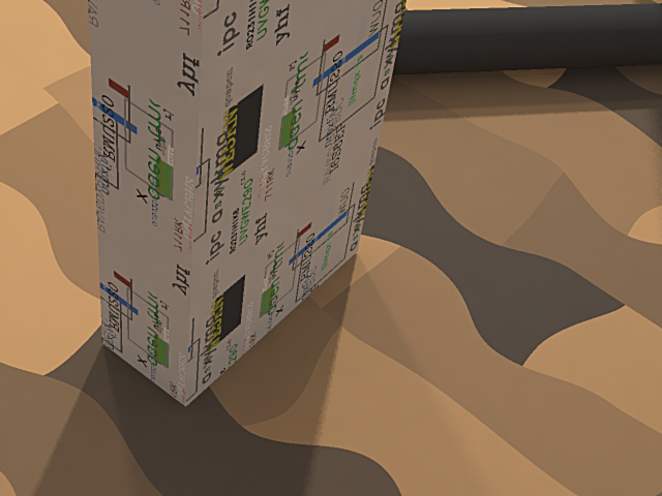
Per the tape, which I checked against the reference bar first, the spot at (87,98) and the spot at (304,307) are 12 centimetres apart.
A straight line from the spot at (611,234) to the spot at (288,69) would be 18 centimetres long.
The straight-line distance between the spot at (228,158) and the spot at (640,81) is 25 centimetres.
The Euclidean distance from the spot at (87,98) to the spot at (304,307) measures 12 centimetres.
